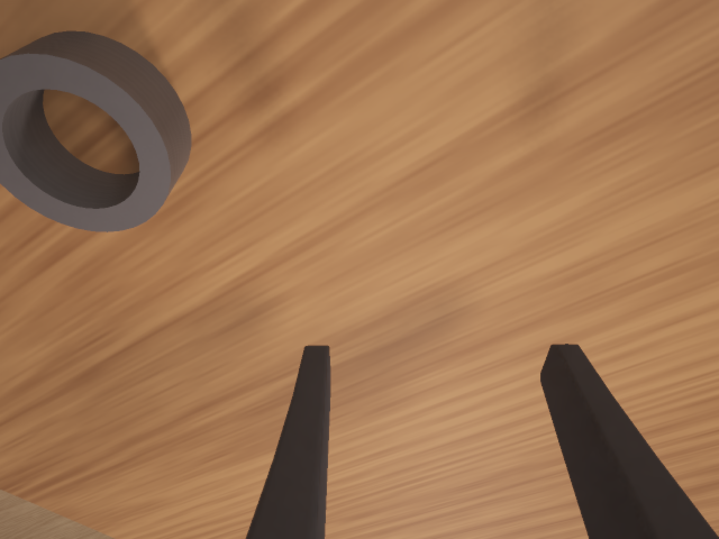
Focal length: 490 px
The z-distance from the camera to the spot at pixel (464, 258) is 165 mm.
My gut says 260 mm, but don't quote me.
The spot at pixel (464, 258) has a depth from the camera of 165 mm.
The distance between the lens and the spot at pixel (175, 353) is 197 mm.
